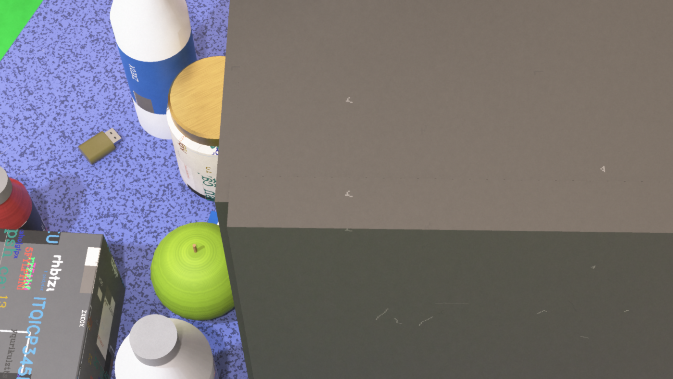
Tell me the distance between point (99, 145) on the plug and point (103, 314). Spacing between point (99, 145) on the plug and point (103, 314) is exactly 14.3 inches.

14.3 inches

